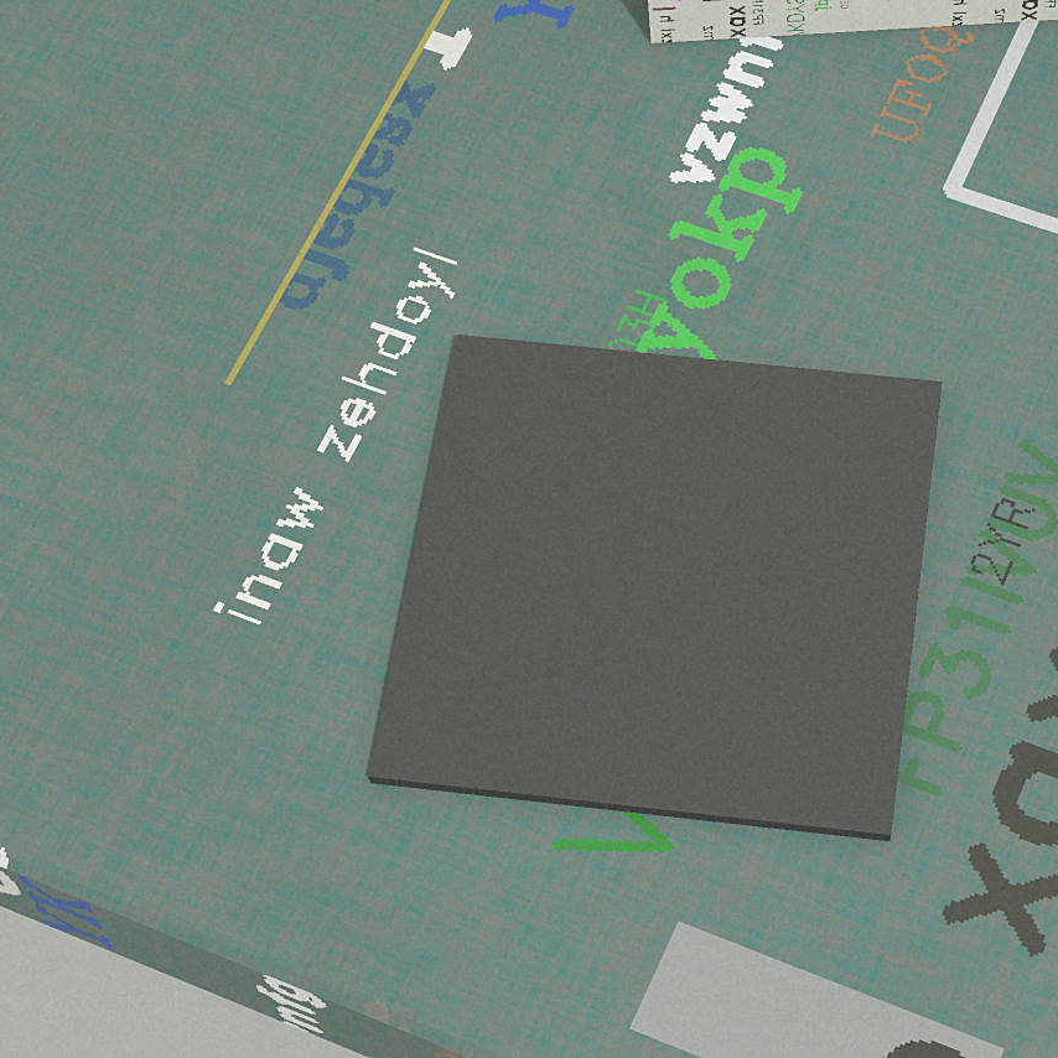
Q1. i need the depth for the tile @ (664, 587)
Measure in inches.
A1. Looks like 23.2 inches.

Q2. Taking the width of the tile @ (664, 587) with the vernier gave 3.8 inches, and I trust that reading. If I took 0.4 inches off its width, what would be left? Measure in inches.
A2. It works out to 3.4 inches.

